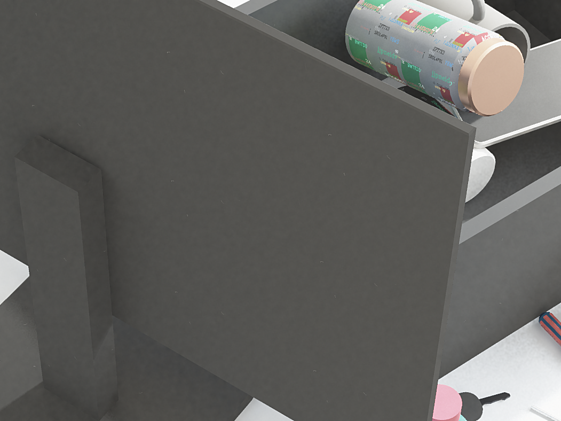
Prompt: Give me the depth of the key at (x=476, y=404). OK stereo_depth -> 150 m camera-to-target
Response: It looks closer to 145.5 centimeters, so I'd double-check that 150 m.

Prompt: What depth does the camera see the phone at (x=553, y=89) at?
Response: approx. 158.1 centimeters

